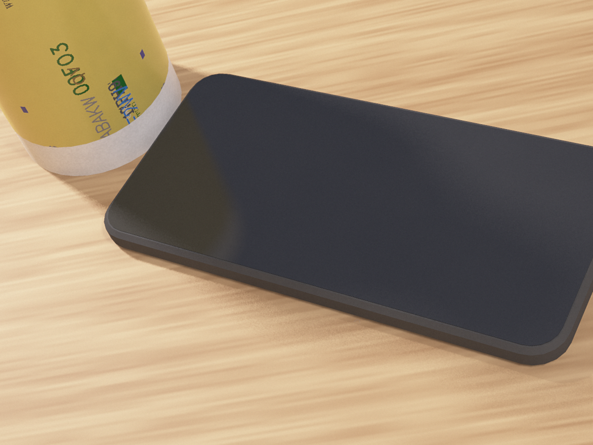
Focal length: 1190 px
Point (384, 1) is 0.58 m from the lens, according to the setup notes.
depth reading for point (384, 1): 0.58 m.
